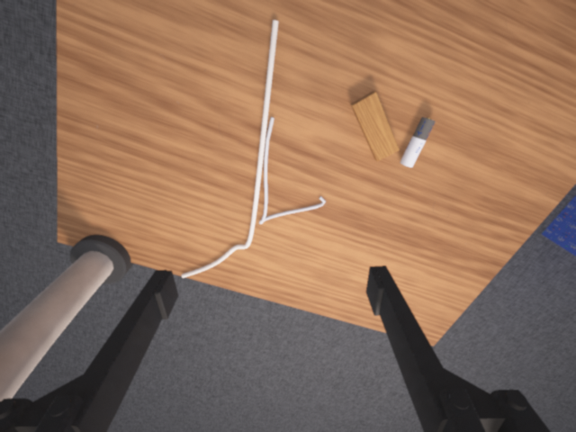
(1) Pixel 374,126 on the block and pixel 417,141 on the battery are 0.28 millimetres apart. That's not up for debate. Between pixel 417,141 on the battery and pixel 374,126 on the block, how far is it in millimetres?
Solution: 0.28 millimetres can't be right. It looks like about 62 millimetres.
